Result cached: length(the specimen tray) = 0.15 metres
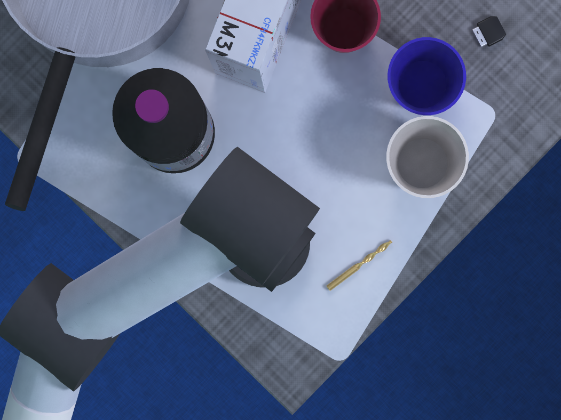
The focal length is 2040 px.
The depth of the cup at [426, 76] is 2.2 metres.
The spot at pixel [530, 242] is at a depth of 2.88 metres.
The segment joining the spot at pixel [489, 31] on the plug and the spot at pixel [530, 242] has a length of 0.74 metres.
